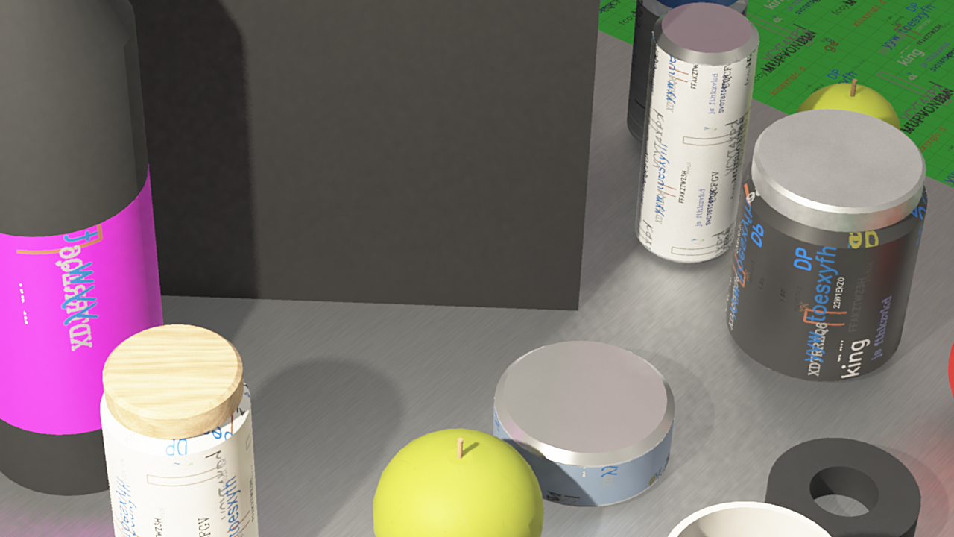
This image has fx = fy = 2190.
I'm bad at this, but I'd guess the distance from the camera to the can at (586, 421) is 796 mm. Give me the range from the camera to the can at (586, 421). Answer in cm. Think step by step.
True span ≈ 8.3 cm
Opposite edges: (493, 413), (671, 433)
Span in the image = sqrt((671 - 493)^2 + (433 - 413)^2) = 179 px
Depth = focal length * true span / span in the image = 2190 * 8.3 / 179 = 101.5 cm
